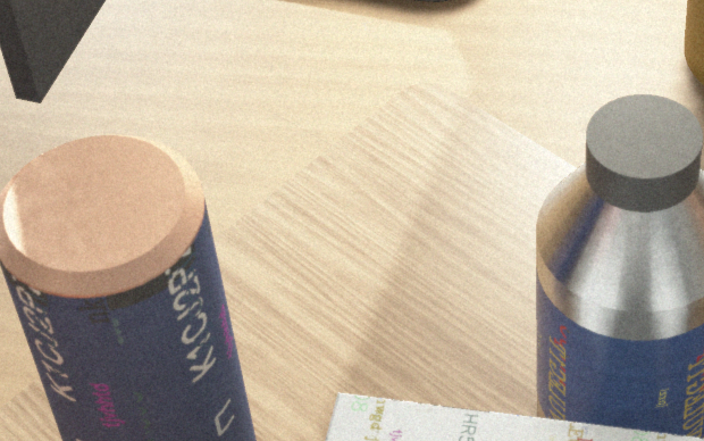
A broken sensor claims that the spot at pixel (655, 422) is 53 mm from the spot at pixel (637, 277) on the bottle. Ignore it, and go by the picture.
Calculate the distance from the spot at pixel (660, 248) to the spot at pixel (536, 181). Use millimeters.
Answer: 156 mm
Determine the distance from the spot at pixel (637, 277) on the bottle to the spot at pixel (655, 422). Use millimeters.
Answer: 60 mm
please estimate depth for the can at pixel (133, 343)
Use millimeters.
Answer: 454 mm
